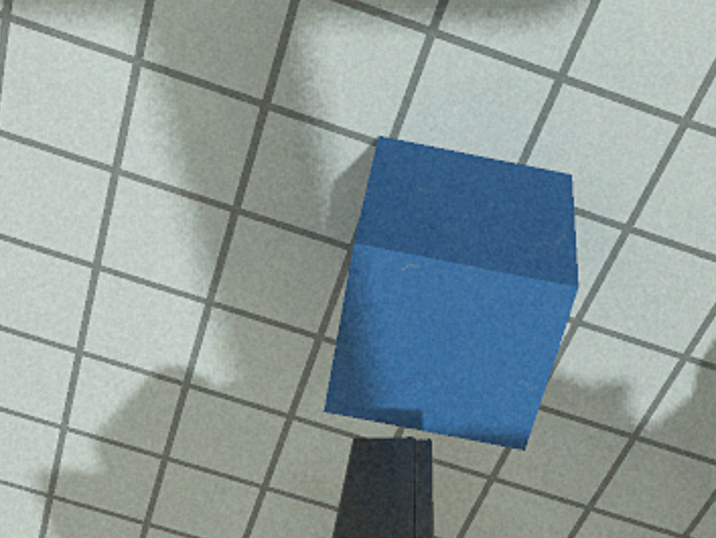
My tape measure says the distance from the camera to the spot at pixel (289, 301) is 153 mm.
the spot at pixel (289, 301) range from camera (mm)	153
